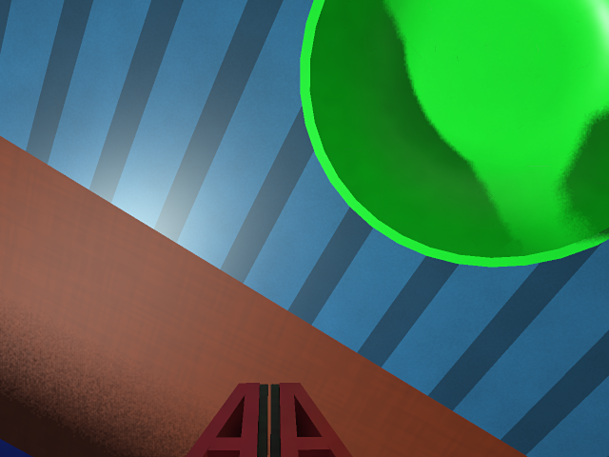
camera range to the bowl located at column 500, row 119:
6.5 inches
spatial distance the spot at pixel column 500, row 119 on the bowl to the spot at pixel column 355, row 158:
1.9 inches
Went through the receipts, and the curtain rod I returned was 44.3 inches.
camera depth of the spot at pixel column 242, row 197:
7.9 inches
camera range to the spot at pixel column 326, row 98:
6.1 inches
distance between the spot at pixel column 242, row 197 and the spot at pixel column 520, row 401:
5.4 inches
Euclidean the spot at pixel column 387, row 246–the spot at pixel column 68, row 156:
5.5 inches
